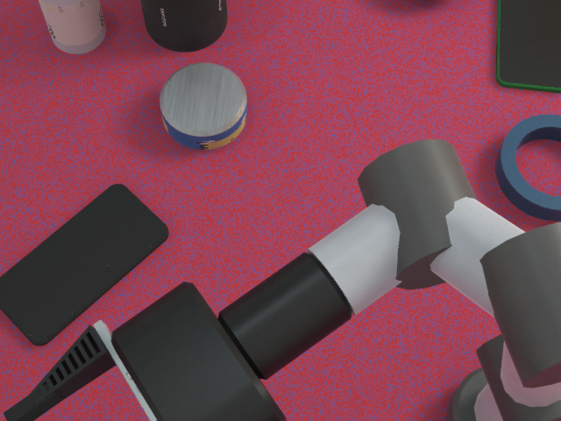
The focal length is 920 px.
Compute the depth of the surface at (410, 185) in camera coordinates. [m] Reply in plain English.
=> The surface at (410, 185) sits about 0.529 meters away.
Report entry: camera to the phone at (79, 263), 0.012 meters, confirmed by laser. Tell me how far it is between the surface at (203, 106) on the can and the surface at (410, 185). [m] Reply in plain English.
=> 0.4 meters or so.
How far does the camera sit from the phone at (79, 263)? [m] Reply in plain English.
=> That 0.012 meters doesn't fit this picture. I'd estimate 0.846 meters.
